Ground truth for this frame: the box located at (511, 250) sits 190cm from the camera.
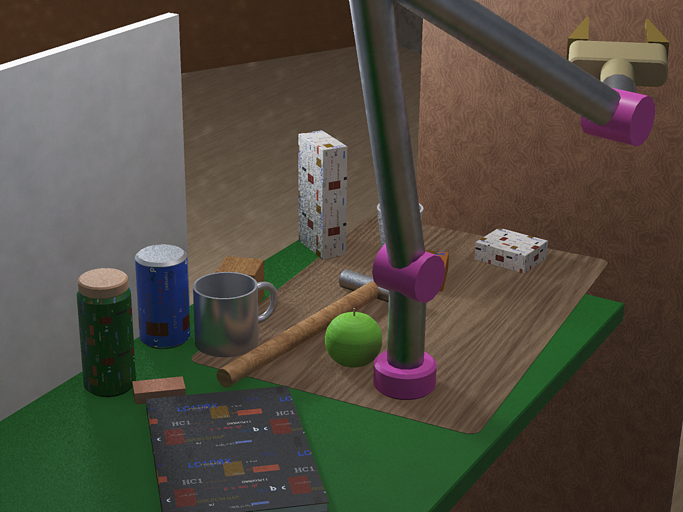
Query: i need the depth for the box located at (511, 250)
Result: 190cm.
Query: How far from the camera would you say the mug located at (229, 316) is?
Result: 163cm.
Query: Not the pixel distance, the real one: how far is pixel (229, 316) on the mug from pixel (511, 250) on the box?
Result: 48cm.
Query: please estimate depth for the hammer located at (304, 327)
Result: 168cm.
